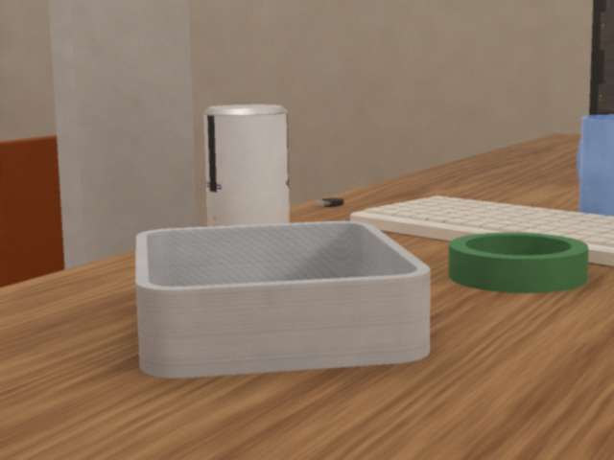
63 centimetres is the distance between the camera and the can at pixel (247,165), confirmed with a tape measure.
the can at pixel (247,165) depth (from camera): 63 centimetres
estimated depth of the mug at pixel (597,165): 73.6 centimetres
